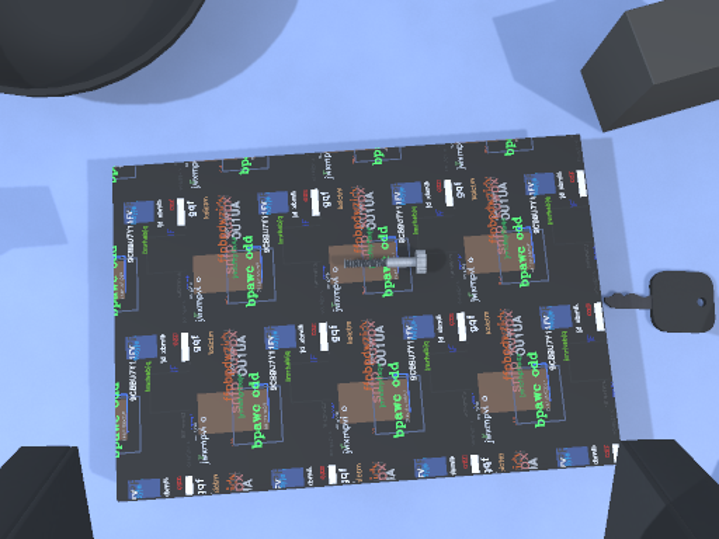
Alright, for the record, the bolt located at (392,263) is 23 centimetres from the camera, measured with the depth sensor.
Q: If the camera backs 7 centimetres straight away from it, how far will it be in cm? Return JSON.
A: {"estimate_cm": 30}
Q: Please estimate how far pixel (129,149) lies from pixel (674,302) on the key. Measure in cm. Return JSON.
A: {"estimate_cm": 23.5}
